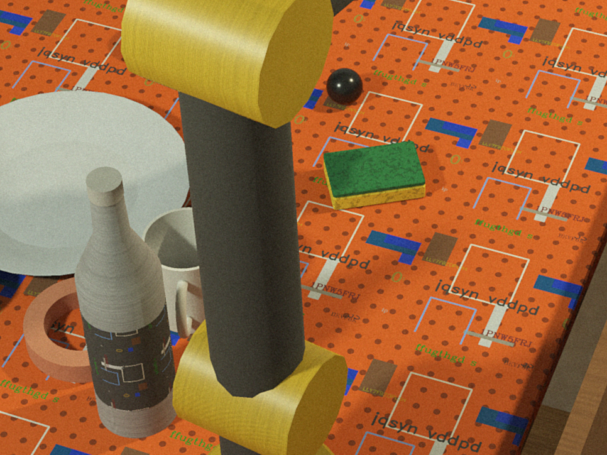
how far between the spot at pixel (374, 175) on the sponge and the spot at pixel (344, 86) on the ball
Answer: approx. 13 centimetres
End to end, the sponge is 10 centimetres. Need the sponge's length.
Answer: 10 centimetres
